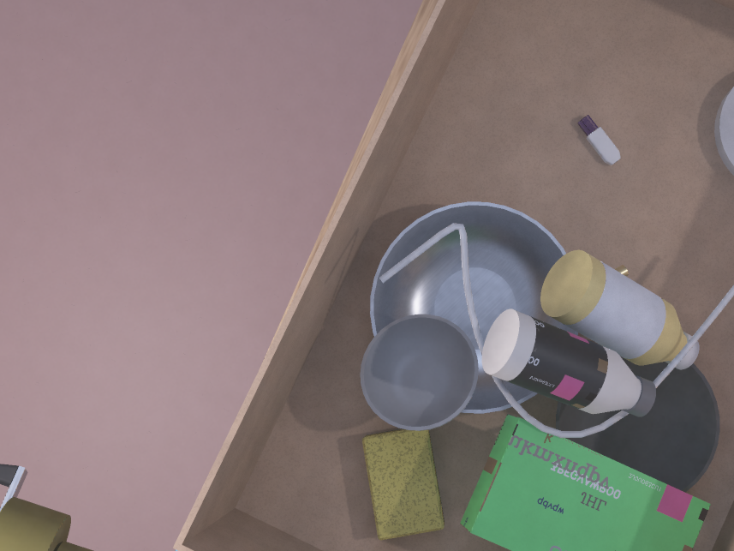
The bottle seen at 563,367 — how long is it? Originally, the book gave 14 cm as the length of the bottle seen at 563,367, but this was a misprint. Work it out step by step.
Distance ≈ 101.9 cm
Endpoints: (486, 336), (654, 402)
Size in pixels = √((654 - 486)² + (402 - 336)²) = 180 px
Focal length ≈ 1320 px
Real size = distance × size in pixels / focal length = 101.9 × 180 / 1320 = 13.9 cm
